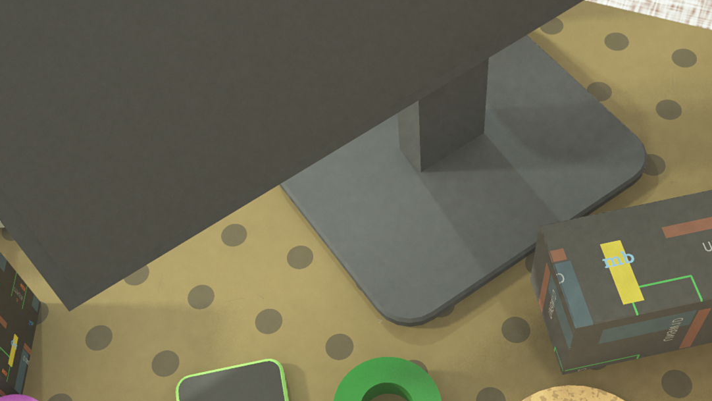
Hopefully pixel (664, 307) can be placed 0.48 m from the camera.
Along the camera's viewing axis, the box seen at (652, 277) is 0.545 m out.
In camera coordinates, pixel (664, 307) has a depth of 0.535 m.
